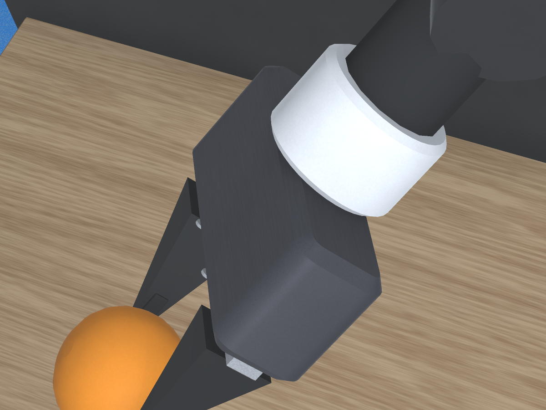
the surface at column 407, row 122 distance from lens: 685 mm.
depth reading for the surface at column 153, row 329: 758 mm.
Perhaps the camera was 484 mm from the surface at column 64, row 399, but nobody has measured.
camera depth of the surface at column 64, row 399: 757 mm.
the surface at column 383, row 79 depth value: 680 mm.
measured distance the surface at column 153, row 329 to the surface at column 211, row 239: 58 mm.
